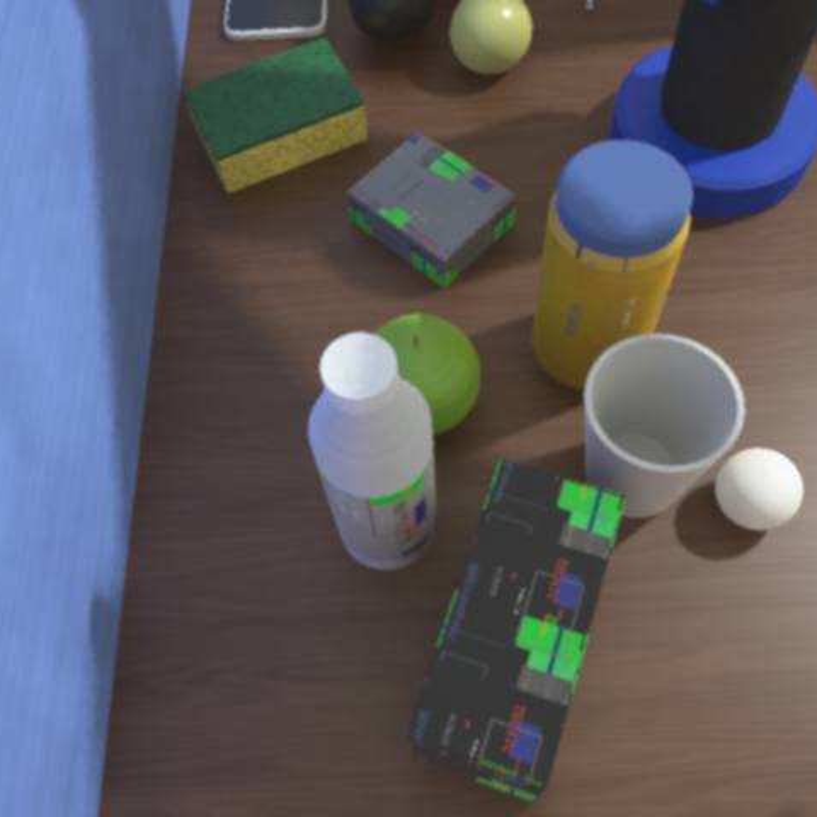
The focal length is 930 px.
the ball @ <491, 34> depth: 62.9 cm
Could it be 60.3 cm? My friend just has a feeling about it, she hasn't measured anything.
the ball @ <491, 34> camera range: 62.9 cm
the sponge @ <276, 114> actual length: 10.8 cm
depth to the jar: 43.5 cm
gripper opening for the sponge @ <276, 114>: 7.6 cm
